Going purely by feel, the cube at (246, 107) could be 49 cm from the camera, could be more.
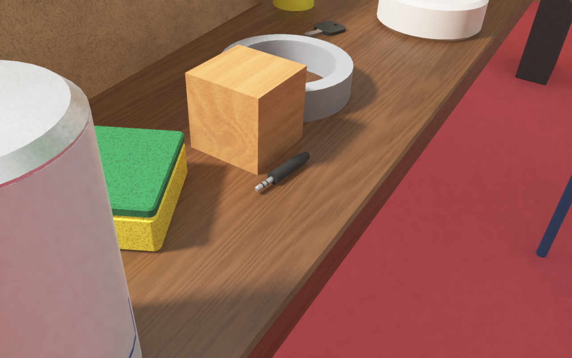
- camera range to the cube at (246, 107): 29.5 cm.
